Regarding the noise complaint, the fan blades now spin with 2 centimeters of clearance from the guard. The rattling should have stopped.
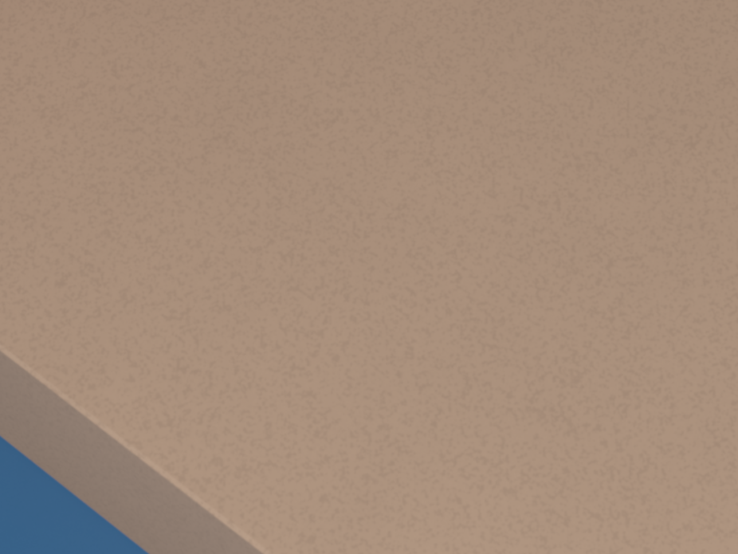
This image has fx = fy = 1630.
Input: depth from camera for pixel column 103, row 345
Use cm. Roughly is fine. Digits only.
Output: 30
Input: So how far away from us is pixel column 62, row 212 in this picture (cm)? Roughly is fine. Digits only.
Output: 32
